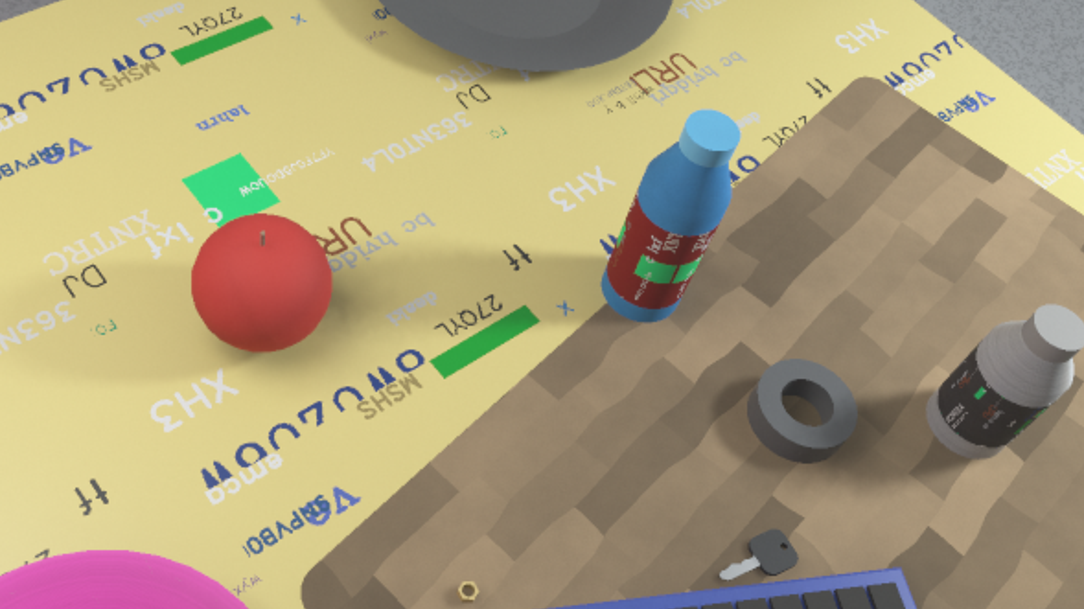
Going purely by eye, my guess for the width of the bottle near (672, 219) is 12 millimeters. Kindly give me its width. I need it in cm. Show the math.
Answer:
Depth ≈ 67.5 cm
Opposite edges: (635, 195), (712, 234)
Apparent span = √((712 - 635)² + (234 - 195)²) = 86 px
Focal length ≈ 1200 px
Physical span = depth × apparent span / focal length = 67.5 × 86 / 1200 = 4.8 cm
